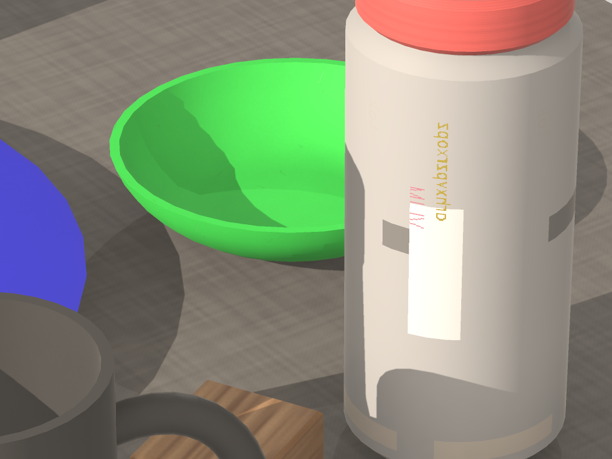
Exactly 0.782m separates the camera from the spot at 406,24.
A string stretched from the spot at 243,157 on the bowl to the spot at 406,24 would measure 0.219m.
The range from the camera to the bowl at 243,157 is 0.995m.
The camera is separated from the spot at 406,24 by 0.782m.
